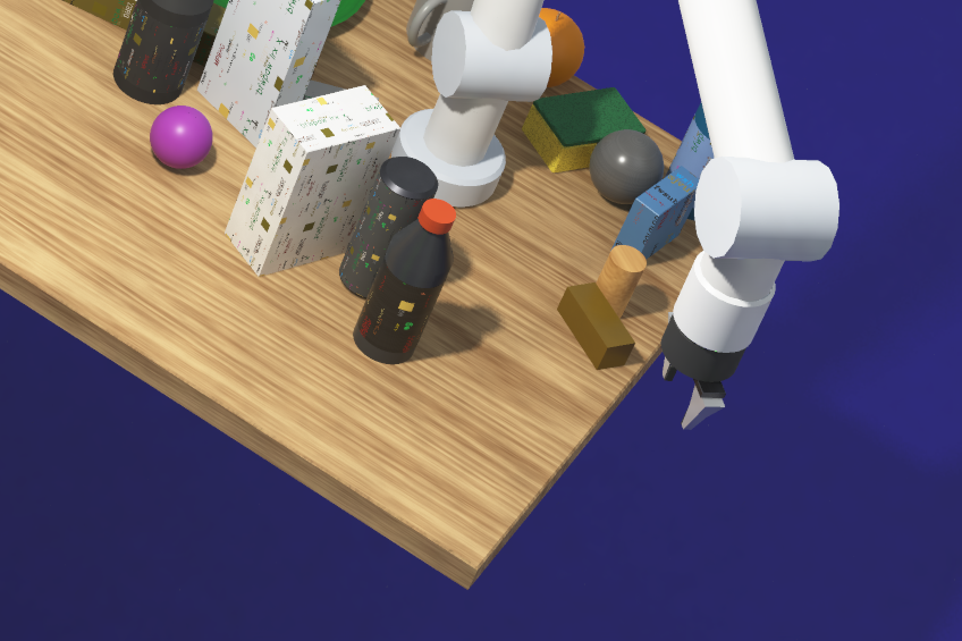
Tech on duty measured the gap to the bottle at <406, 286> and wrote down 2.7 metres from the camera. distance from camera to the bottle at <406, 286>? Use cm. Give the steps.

Distance from the camera ≈ 270.0 cm (given)
So the depth is 270.0 cm.
